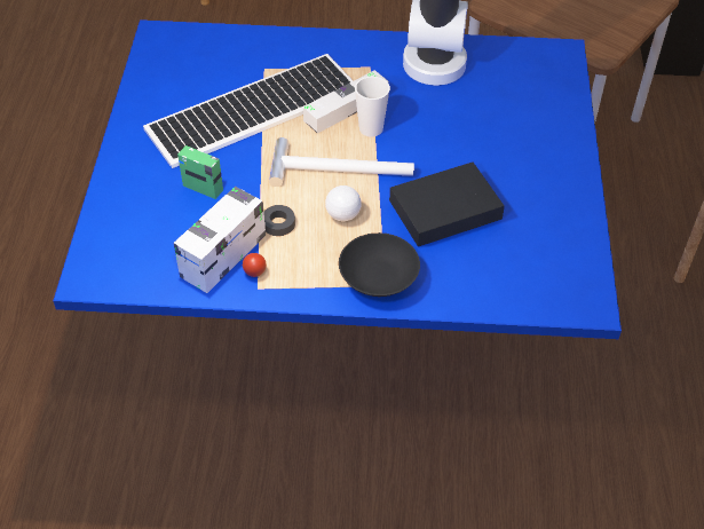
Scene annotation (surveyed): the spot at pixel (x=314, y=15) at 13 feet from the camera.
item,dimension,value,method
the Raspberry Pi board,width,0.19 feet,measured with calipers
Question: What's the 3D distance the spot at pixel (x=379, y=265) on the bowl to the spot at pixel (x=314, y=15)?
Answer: Approx. 7 feet

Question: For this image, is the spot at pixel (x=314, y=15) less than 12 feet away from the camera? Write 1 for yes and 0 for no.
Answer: 0

